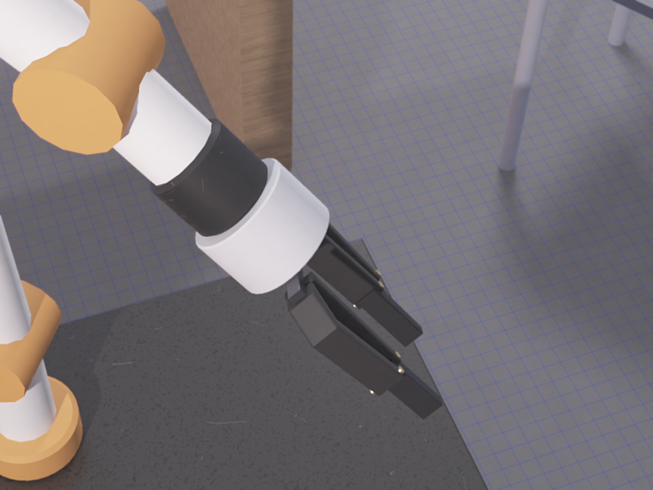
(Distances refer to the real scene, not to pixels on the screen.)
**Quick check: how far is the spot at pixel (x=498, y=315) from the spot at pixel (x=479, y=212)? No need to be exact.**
Close to 20 centimetres.

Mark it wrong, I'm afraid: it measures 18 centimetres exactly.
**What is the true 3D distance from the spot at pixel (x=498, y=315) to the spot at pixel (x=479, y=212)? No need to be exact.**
18 centimetres

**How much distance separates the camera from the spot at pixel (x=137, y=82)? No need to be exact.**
Depth: 63 centimetres.

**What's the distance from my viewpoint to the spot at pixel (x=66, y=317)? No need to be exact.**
The depth is 177 centimetres.

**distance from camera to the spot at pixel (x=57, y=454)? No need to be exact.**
The depth is 91 centimetres.

